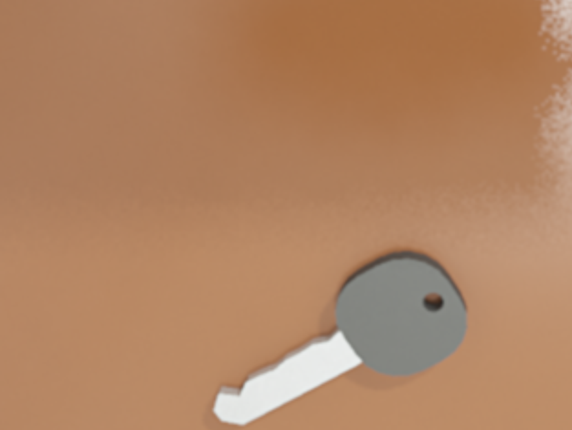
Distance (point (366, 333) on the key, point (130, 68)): 0.064 m
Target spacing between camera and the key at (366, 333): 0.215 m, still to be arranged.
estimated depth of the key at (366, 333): 0.219 m
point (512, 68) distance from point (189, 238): 0.067 m
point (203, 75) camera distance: 0.209 m
